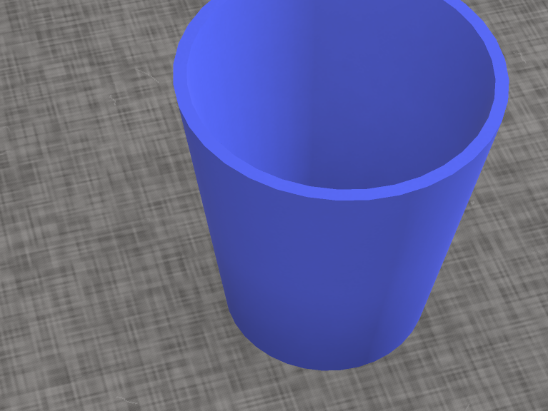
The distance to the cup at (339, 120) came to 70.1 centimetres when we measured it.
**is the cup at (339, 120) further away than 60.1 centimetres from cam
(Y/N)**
Y

